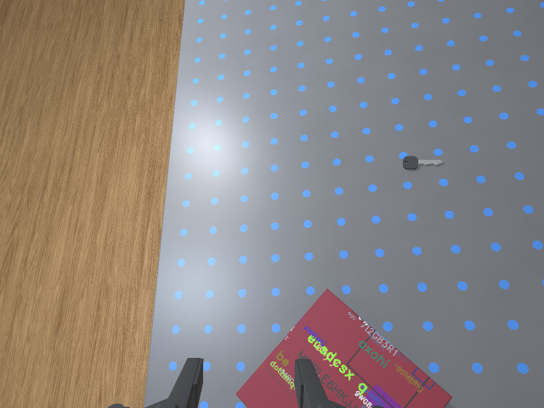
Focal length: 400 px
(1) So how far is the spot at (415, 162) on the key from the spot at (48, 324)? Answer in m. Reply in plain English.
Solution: Straight line: 1.506m.
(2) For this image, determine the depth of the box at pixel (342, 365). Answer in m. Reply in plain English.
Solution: Close to 0.422m.
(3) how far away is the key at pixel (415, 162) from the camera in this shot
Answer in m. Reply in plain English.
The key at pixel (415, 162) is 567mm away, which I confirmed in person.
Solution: It's 0.567m, as stated.
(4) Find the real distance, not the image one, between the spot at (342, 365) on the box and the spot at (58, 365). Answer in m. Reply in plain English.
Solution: It comes to 1.435m.
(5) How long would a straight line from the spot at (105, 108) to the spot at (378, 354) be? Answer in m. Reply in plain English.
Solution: 1.848m
